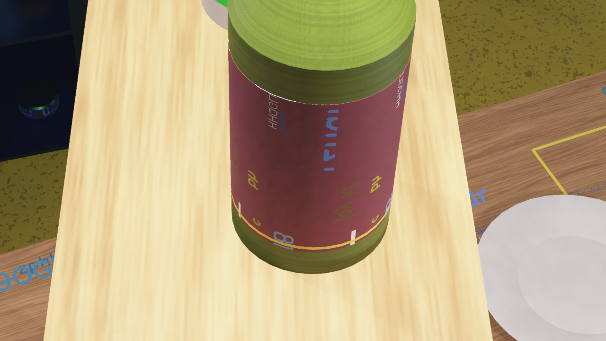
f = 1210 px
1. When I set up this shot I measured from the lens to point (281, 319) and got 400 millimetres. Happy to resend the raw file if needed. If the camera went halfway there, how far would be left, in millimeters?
200 millimetres
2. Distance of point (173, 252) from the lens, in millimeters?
417 millimetres
